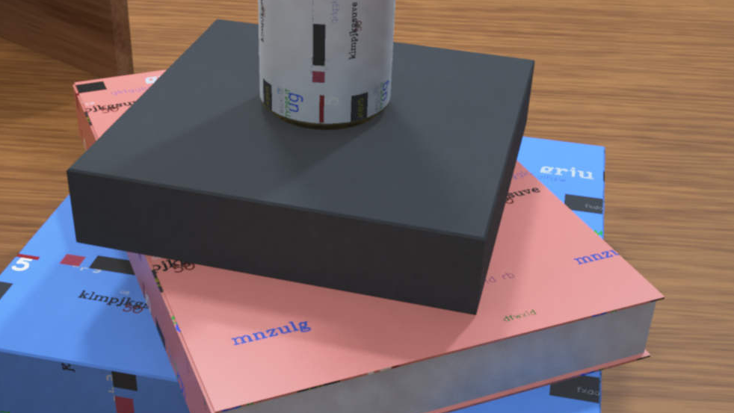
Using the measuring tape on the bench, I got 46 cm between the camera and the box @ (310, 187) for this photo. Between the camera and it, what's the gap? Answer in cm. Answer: 46cm
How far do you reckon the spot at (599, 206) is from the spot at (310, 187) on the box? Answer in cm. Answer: 21.4cm
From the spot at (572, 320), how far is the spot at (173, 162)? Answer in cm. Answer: 19.4cm
